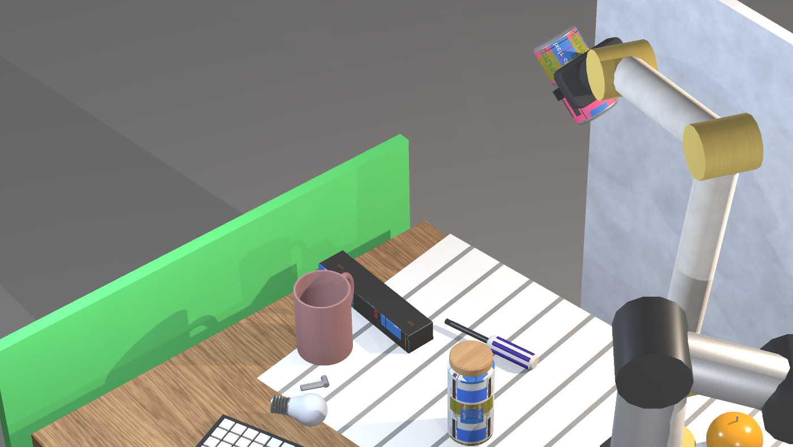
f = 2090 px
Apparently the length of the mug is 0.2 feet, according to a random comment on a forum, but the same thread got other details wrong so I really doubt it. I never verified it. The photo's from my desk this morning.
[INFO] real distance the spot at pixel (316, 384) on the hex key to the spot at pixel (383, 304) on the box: 0.5 feet.
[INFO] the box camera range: 9.8 feet.
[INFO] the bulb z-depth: 9.3 feet.
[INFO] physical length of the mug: 0.4 feet.
